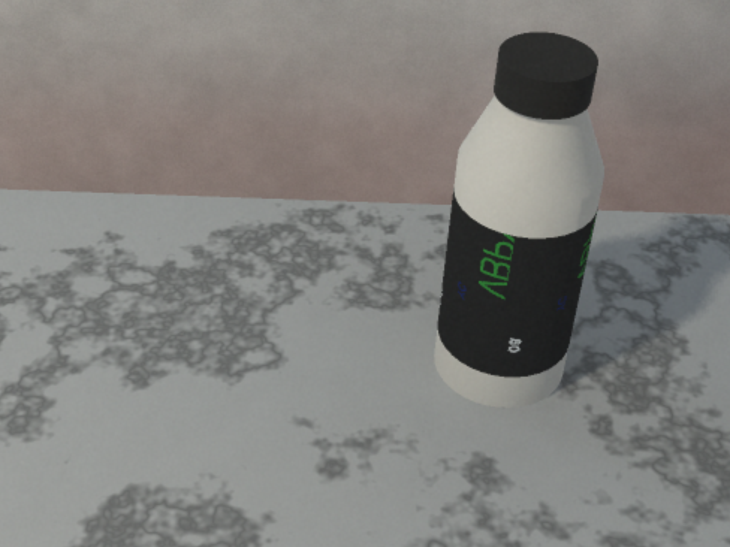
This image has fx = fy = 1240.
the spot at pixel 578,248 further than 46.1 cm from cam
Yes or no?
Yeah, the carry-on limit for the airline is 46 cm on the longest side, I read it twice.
No
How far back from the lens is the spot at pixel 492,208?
About 38.6 cm
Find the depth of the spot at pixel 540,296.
About 40.5 cm
